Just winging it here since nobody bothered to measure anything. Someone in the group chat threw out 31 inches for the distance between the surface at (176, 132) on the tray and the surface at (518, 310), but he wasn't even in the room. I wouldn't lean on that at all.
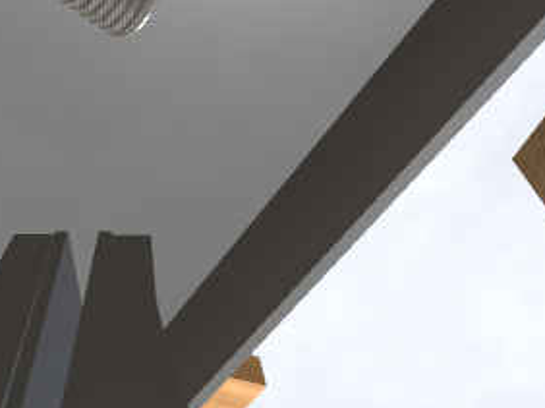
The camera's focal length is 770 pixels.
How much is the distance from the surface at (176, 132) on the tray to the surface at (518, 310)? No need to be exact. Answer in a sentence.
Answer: The distance is about 7 inches.
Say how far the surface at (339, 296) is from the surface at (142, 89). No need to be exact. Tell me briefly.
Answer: About 5 inches, straight-line.
